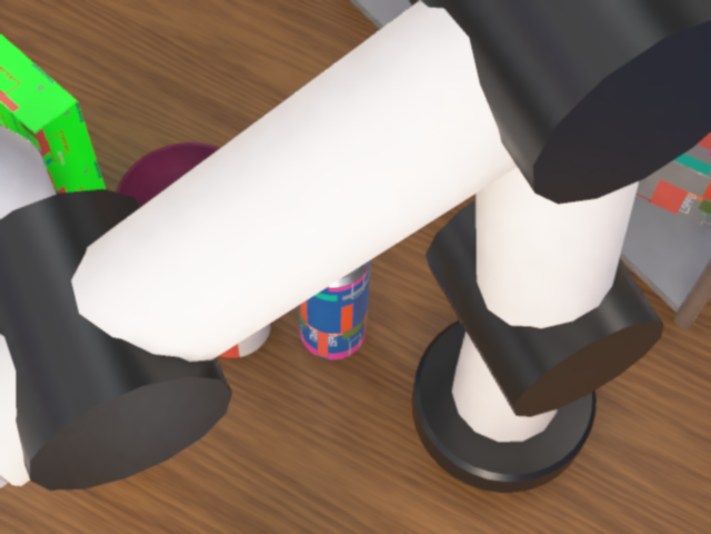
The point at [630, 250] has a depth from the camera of 94.9 cm.
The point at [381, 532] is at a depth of 84.3 cm.
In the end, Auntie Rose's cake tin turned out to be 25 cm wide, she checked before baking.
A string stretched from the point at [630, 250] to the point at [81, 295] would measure 54.5 cm.
